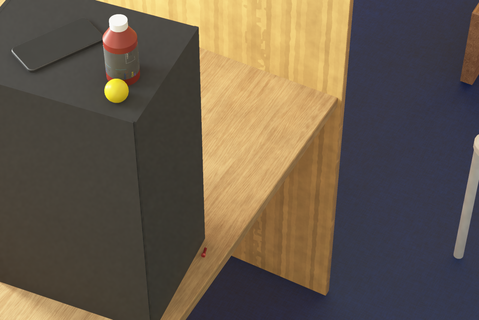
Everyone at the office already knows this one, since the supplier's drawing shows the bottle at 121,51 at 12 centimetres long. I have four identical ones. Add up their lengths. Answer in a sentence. That would be 48 centimetres.
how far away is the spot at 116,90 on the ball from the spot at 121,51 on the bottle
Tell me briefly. Straight line: 7 centimetres.
